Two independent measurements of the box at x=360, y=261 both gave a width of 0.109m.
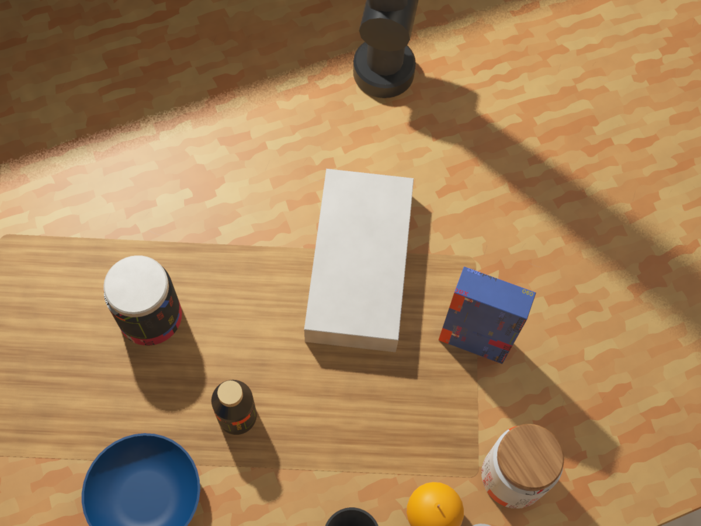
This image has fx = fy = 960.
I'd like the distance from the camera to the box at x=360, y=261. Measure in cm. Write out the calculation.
Real span = 10.9 cm (given)
Edges: (314, 255), (405, 265)
Apparent span = √((405 − 314)² + (265 − 255)²) = 92 px
Depth = focal length × real span ÷ apparent span = 960 × 10.9 ÷ 92 = 113.7 cm
